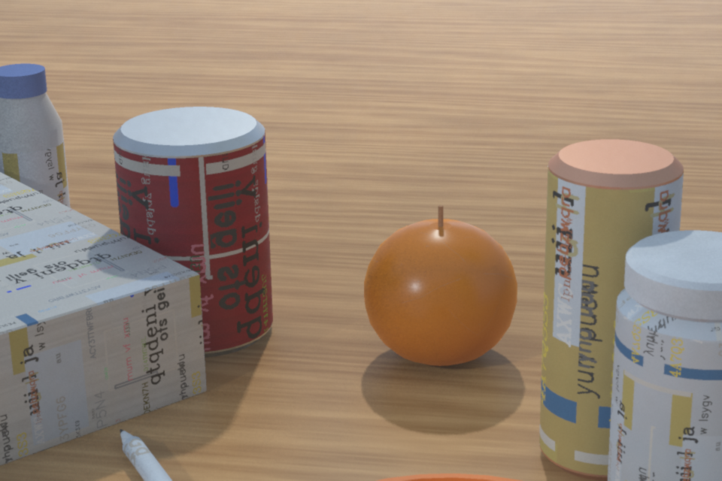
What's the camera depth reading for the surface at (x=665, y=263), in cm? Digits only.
52.5
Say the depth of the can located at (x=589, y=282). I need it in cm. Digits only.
57
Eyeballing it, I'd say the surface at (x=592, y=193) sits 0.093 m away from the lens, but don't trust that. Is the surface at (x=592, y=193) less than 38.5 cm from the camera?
No.
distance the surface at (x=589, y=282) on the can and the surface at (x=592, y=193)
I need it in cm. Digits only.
3.7
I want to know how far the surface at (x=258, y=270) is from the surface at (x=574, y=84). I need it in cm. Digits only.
54.2
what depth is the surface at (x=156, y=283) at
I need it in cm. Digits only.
65.1
